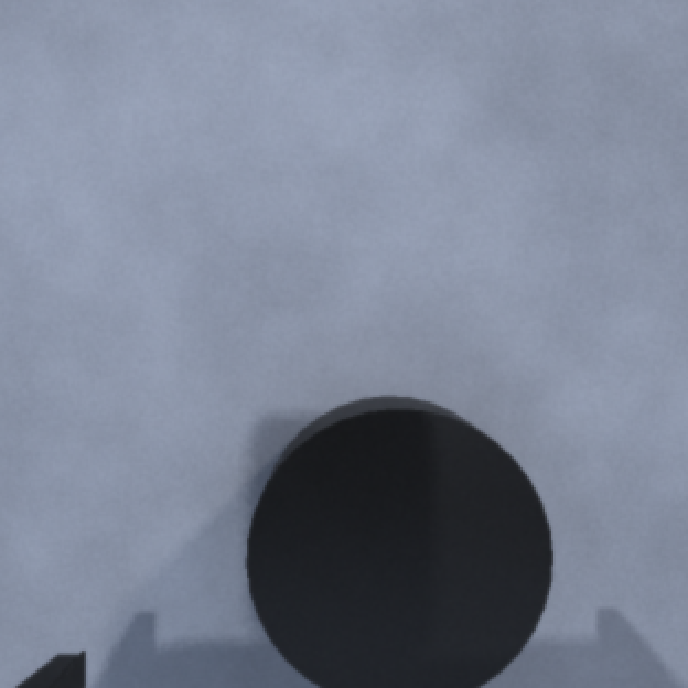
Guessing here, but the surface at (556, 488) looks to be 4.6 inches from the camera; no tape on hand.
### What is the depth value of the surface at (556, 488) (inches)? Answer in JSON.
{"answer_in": 5.7}

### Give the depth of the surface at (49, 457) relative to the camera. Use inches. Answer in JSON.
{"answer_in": 5.6}

